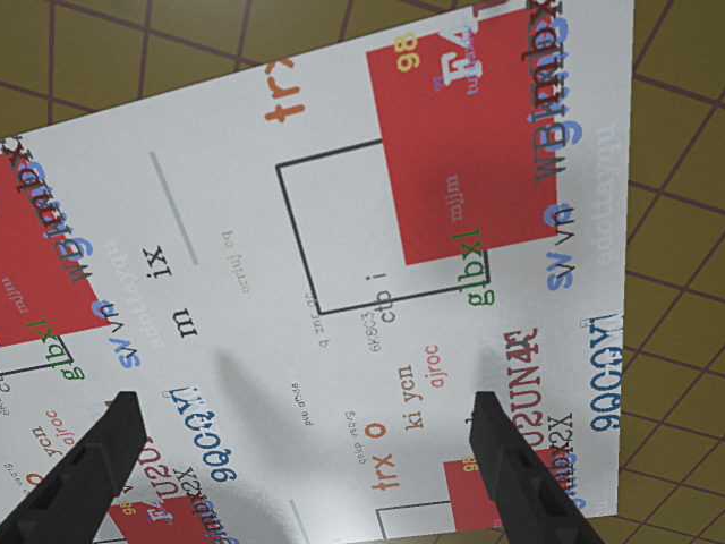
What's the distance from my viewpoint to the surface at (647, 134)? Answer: Around 5.5 inches
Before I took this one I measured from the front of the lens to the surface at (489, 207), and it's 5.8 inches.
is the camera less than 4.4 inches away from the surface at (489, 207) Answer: No
